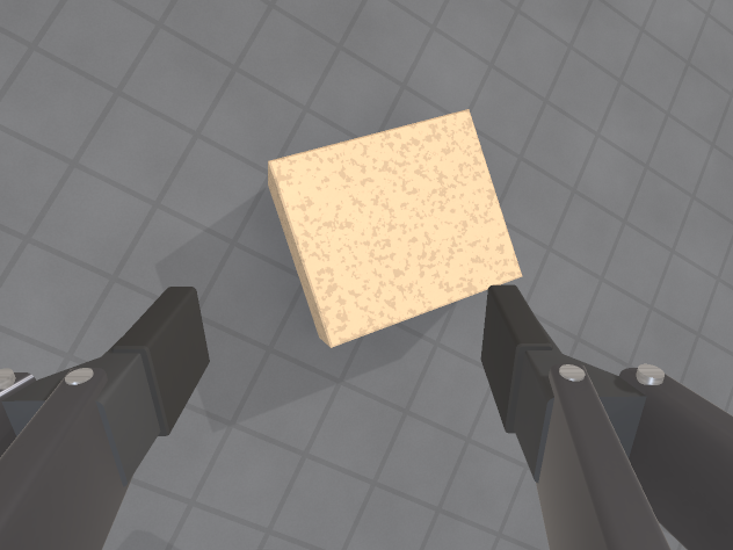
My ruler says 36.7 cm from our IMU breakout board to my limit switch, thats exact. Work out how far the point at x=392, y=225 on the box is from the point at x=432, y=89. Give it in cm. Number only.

9.1

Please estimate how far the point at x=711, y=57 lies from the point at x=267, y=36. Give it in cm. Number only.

25.5

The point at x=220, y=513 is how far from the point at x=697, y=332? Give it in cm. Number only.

26.4

